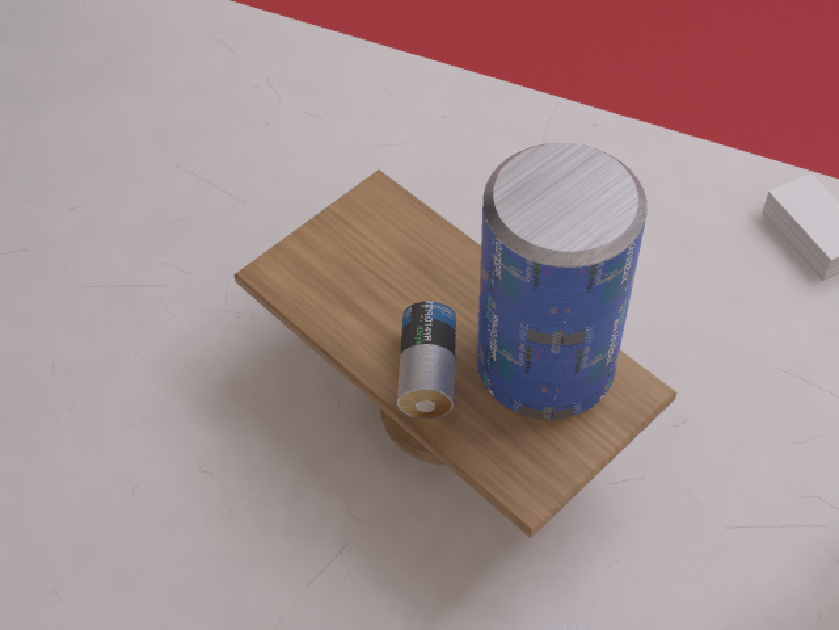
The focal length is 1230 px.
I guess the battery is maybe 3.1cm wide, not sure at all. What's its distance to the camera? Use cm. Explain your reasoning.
Real span ≈ 2.5 cm
Endpoints: (400, 358), (453, 360)
Span in the image = √((453 − 400)² + (360 − 358)²) = 53 px
Distance = focal length × real span ÷ span in the image = 1230 × 2.5 ÷ 53 = 58.0 cm
